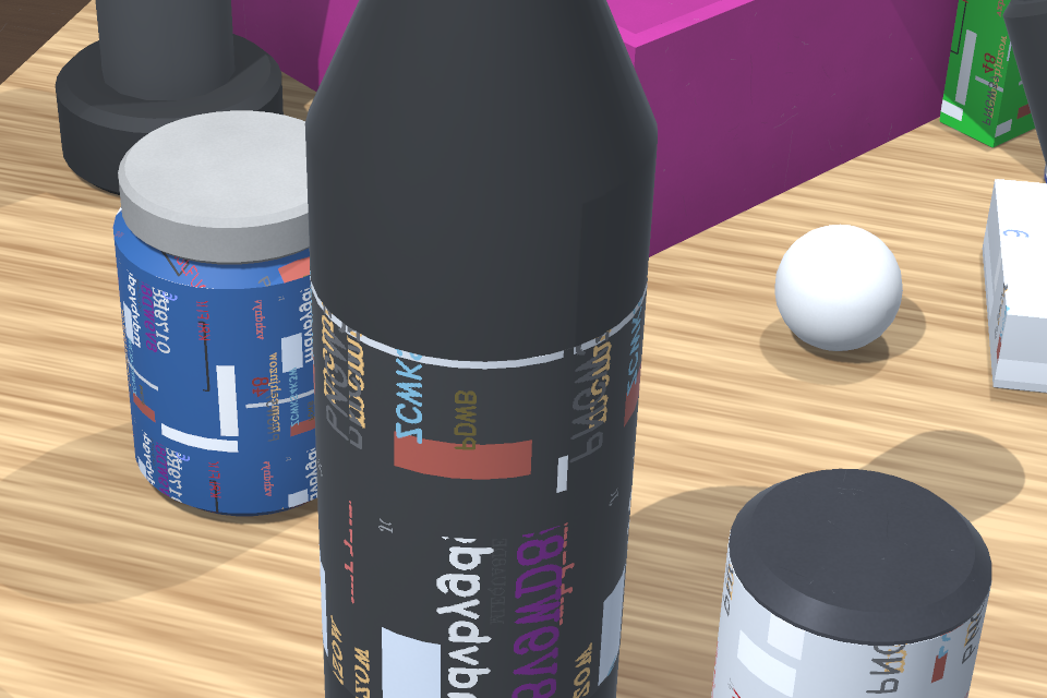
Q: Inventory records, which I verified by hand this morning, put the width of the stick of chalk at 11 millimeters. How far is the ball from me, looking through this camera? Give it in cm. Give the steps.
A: Actual size ~ 4.2 cm
Edges: (782, 259), (895, 316)
Apparent size = sqrt((895 - 782)**2 + (316 - 259)**2) = 127 px
Focal length ~ 2080 px
Depth = focal length * actual size / apparent size = 2080 * 4.2 / 127 = 68.8 cm
